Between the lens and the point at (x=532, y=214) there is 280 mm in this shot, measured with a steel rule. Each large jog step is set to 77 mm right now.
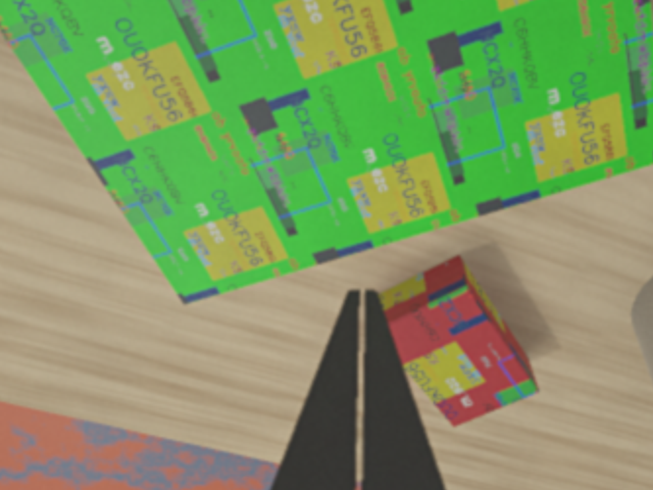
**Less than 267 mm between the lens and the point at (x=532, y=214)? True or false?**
False

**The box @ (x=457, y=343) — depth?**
Around 294 mm

